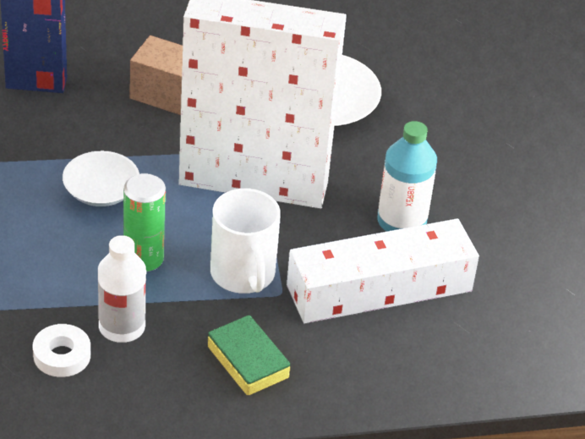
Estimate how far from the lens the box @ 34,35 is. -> The box @ 34,35 sits 2.53 m from the camera.
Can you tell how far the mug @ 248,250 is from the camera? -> The mug @ 248,250 is at a depth of 2.26 m.
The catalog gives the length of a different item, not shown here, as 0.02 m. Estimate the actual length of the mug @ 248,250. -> Along its longest axis, the mug @ 248,250 measures 0.13 m.
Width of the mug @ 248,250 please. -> Width-wise, the mug @ 248,250 comes in at 0.08 m.
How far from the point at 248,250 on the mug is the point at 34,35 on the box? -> The direct distance between the point at 34,35 on the box and the point at 248,250 on the mug works out to 0.5 m.
